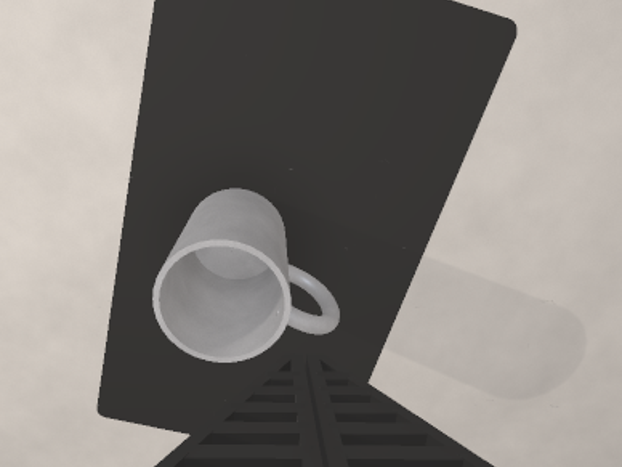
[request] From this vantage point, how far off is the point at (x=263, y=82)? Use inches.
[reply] 10.8 inches.
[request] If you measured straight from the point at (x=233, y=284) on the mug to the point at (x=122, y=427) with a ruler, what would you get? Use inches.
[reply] 6.6 inches.
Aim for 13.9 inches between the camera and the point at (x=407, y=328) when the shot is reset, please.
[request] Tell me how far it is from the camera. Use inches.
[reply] 13.3 inches.
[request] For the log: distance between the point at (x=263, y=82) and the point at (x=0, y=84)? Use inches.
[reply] 6.1 inches.
